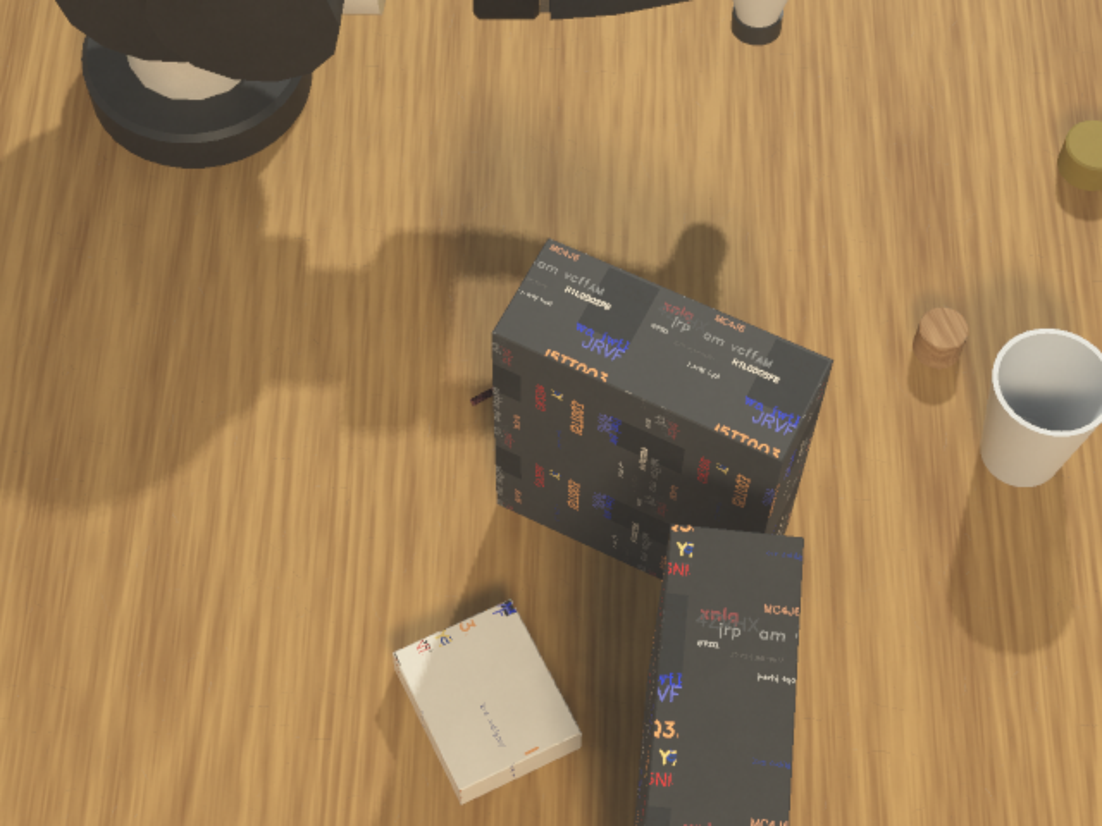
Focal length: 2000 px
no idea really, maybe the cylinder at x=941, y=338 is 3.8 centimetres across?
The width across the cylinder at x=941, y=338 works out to 2.8 centimetres.
